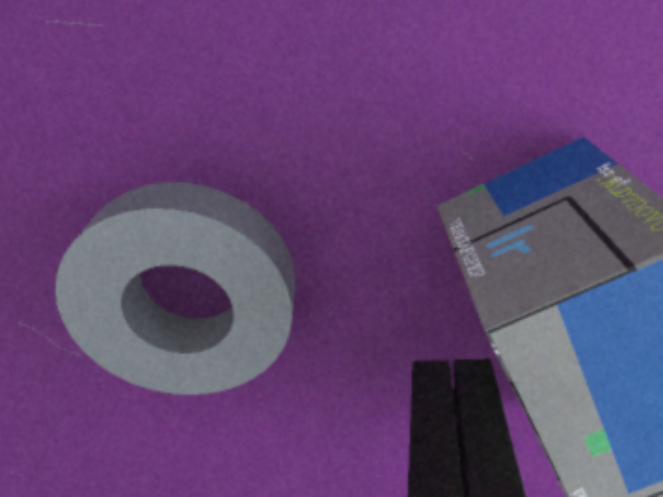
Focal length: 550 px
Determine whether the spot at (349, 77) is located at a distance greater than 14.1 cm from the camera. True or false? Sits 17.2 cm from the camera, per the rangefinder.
True.
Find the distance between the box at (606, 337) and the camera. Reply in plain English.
That's 12.6 cm.
